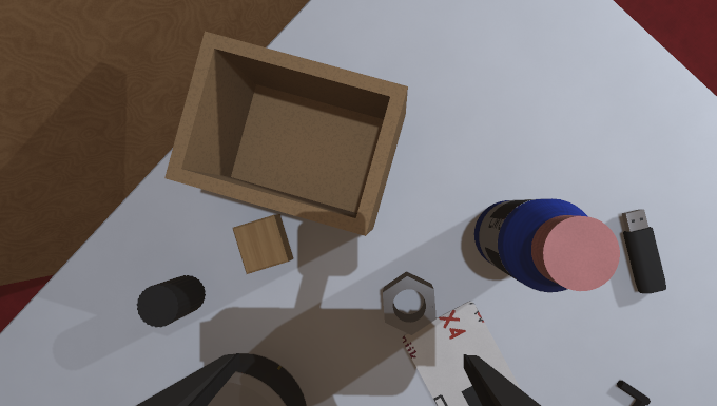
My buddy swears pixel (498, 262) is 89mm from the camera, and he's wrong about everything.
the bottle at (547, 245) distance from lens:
139mm.
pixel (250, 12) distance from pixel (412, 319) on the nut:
702mm.
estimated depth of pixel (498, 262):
186mm.
